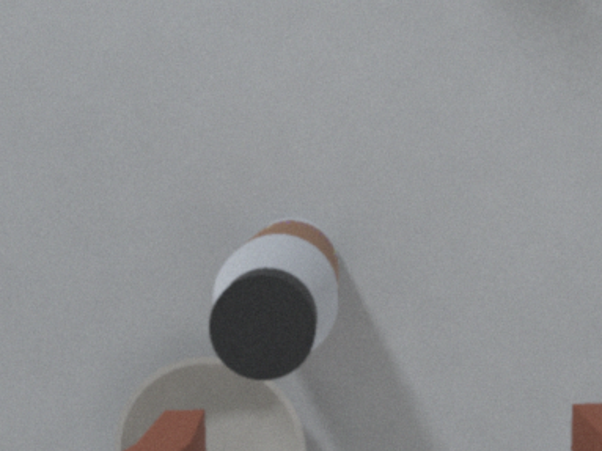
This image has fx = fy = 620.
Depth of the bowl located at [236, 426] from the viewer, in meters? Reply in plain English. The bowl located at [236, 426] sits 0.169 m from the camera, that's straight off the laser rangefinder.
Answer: It's 0.169 m away.
